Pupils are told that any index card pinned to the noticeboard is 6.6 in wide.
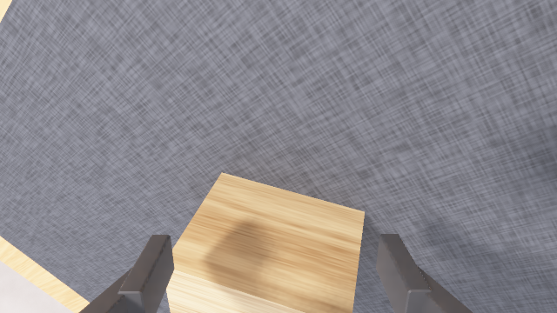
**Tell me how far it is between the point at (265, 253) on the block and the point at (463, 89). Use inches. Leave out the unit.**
4.8

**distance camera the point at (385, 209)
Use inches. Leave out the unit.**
8.2

